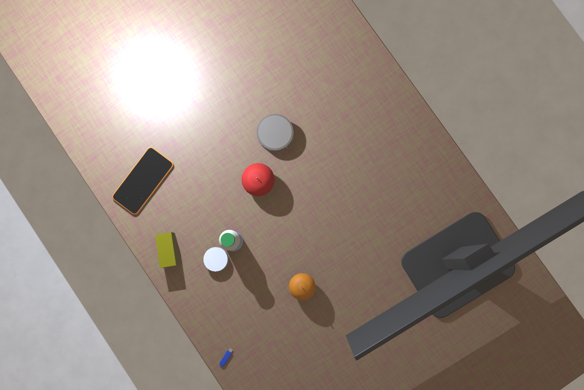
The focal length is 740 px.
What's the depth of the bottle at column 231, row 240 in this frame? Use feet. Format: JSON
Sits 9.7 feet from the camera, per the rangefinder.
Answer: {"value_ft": 9.7}
